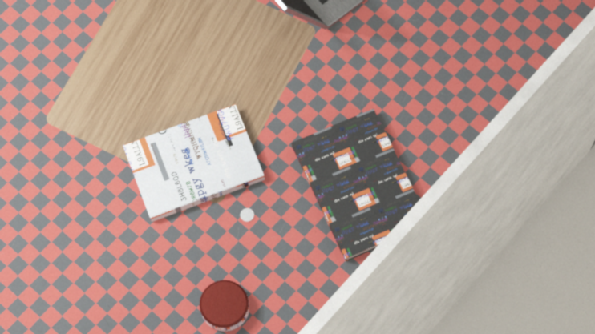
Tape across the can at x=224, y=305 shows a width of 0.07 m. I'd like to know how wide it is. 0.07 m
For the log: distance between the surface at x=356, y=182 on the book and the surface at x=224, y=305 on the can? 0.27 m
